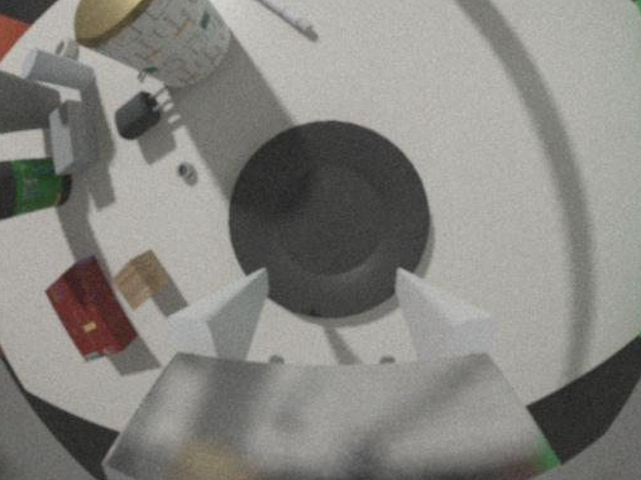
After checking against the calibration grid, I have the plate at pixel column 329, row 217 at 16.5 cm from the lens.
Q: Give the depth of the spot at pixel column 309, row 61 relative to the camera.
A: Approximately 14.3 cm.
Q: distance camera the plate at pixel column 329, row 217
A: 16.5 cm.
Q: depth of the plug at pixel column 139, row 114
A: Approximately 13.1 cm.
